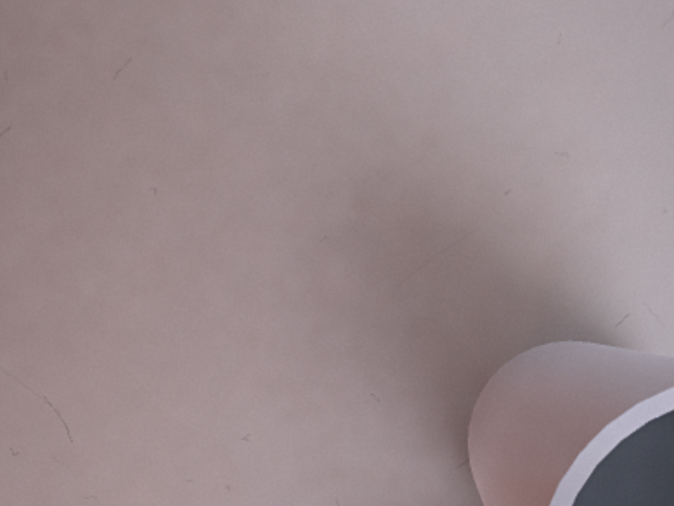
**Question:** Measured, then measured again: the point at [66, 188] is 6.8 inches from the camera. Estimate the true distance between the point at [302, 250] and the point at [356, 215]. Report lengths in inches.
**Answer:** It comes to 0.6 inches.

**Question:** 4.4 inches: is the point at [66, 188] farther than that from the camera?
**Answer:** Yes

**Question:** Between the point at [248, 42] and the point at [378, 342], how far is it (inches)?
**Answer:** 3.4 inches

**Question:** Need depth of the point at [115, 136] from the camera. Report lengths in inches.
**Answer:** Depth: 6.8 inches.

